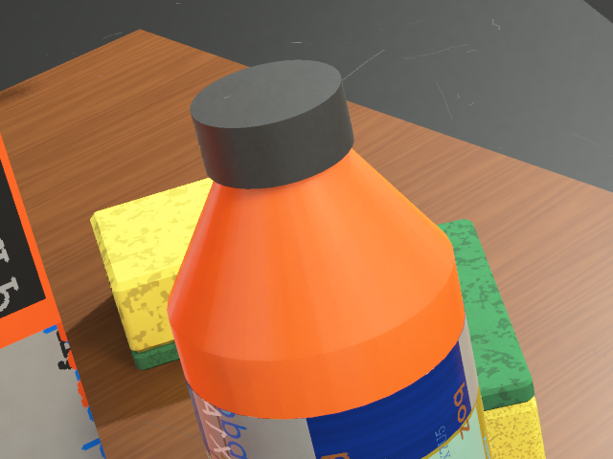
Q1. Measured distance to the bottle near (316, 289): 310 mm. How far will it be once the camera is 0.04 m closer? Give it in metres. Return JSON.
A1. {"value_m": 0.27}

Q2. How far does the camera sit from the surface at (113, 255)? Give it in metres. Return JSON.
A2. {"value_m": 0.505}

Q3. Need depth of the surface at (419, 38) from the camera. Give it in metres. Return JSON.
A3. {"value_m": 0.697}

